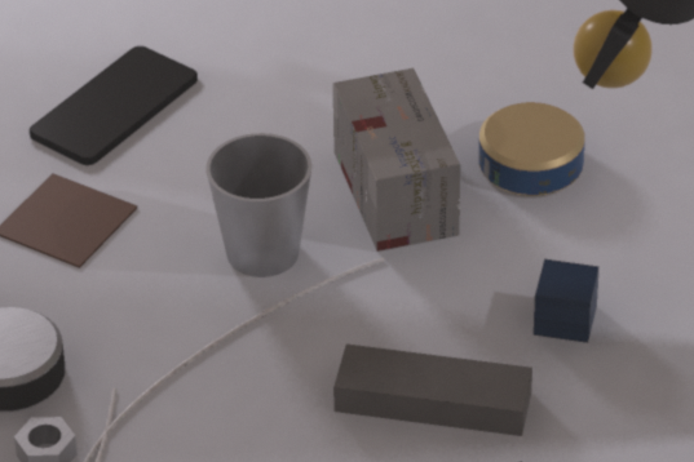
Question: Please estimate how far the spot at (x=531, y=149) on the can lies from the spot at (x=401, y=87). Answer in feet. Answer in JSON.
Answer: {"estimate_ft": 0.4}

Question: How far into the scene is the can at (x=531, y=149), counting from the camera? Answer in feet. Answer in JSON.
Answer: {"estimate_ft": 7.5}

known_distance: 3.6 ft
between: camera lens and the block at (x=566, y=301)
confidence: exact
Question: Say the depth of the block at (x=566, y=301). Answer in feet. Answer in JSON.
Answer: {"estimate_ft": 3.6}

